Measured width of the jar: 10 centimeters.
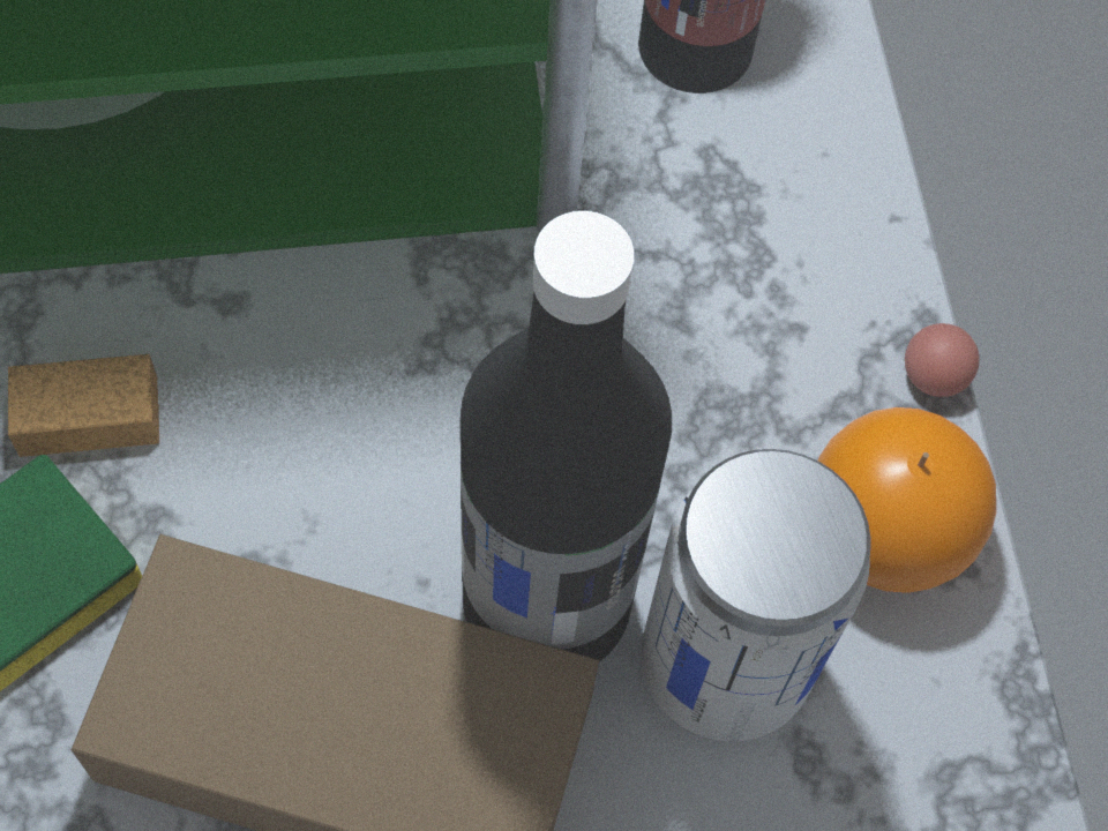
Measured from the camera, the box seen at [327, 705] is 102 centimeters away.
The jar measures 10 centimeters across.
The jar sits 91 centimeters from the camera.
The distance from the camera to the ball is 115 centimeters.
